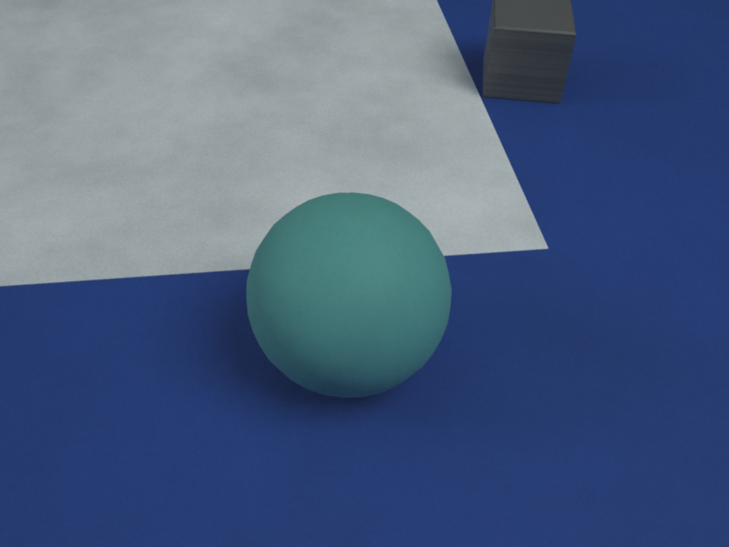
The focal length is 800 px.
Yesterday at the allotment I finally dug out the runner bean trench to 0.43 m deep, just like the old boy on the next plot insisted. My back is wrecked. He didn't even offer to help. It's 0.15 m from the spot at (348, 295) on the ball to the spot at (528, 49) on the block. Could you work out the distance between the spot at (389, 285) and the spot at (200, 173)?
0.11 m
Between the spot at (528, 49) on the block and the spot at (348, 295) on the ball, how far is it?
0.15 m
